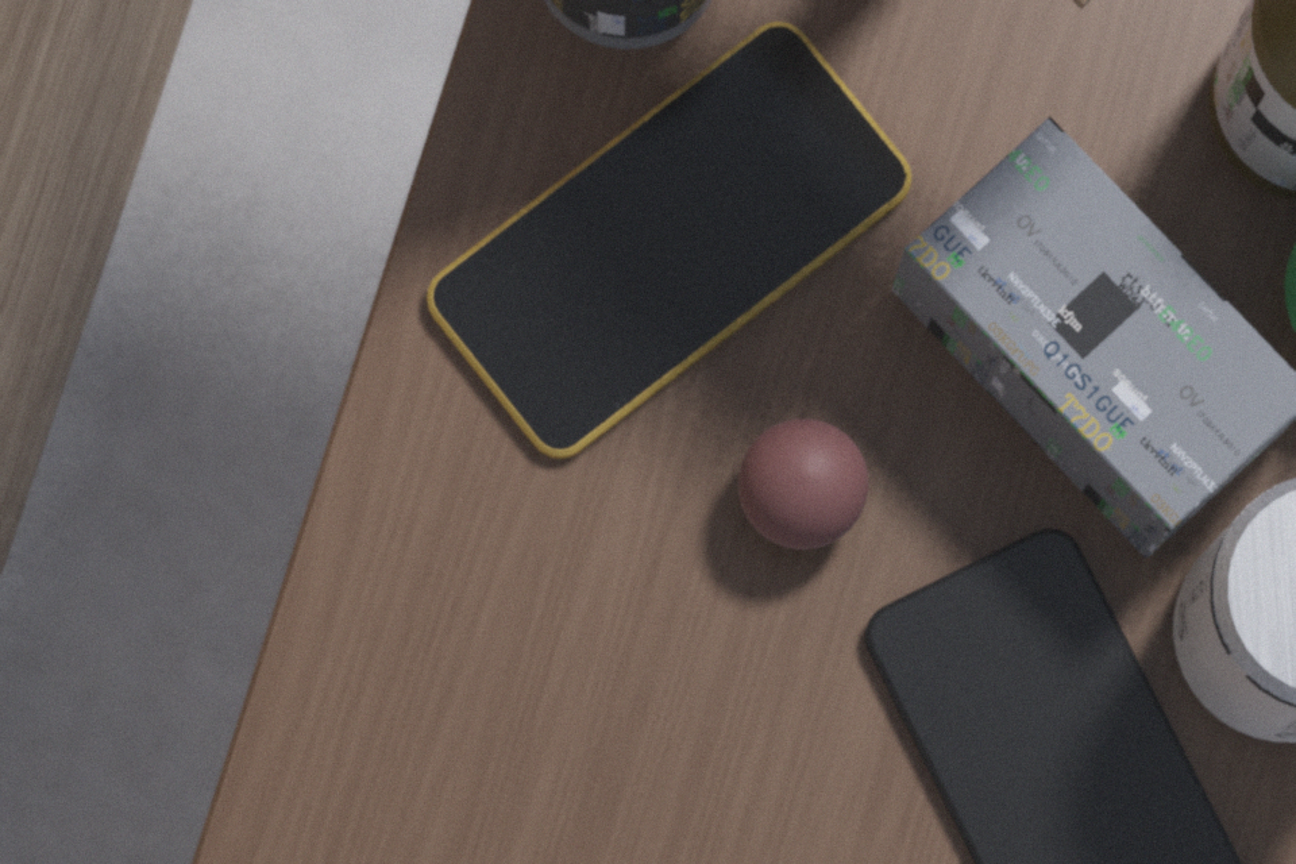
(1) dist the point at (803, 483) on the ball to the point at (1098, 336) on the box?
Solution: Estimated: 11 centimeters.
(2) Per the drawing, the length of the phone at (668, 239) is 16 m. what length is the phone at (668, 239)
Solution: About 16 centimeters, going by the photo. Is 16 m a typo?
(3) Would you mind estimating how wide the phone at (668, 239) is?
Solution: 8 centimeters, roughly.
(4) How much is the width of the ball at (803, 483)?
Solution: Somewhere near 4 centimeters.
